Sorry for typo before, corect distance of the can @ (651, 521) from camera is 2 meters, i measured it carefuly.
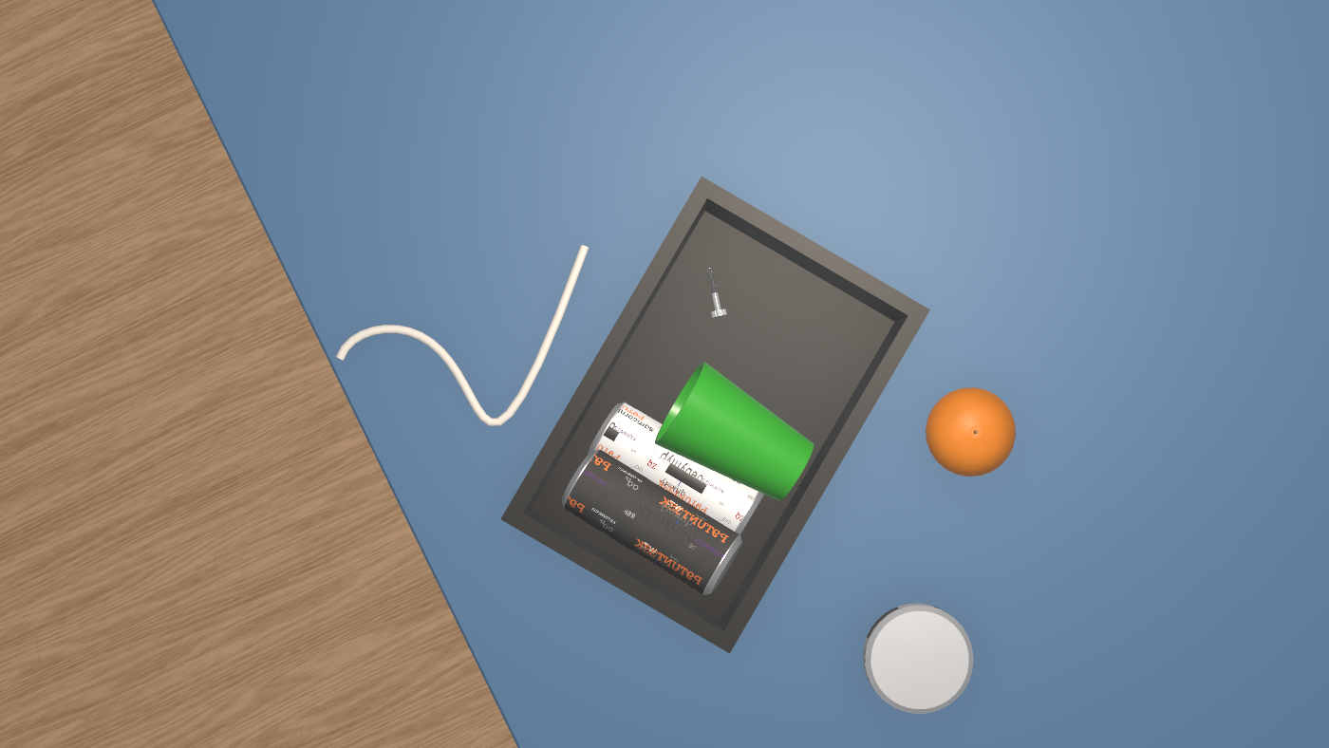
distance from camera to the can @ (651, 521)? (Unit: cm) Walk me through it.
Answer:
Depth = 200.0 cm (your figure)
Answer: 200.0 cm
